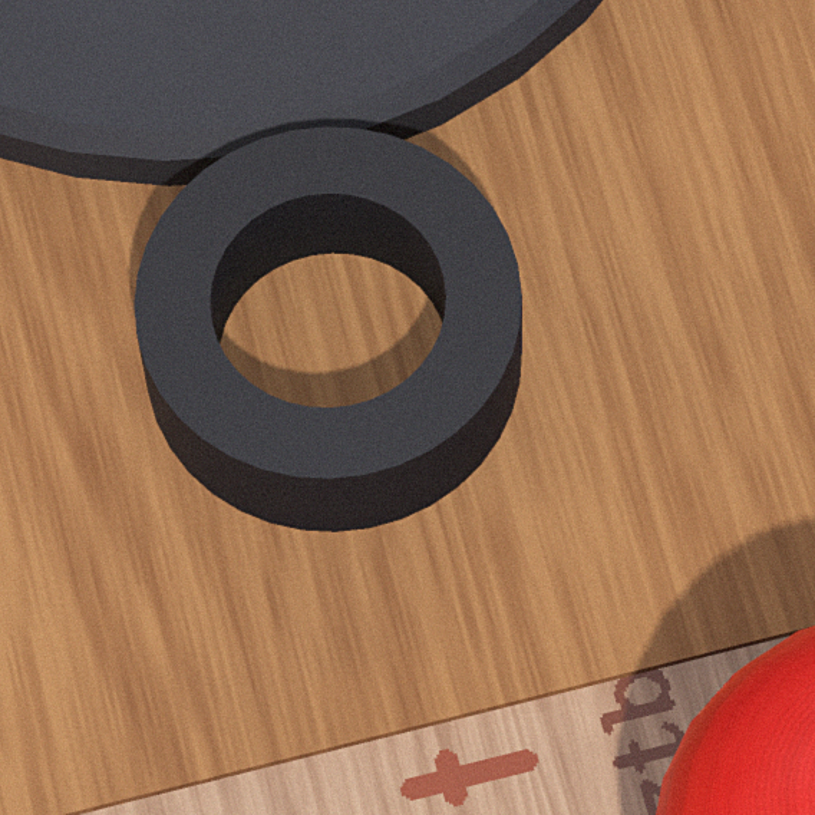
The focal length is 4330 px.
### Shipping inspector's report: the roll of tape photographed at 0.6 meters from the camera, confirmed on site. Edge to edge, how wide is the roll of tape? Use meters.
0.052 meters wide.

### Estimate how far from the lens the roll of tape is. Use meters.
It's 0.6 meters, as stated.

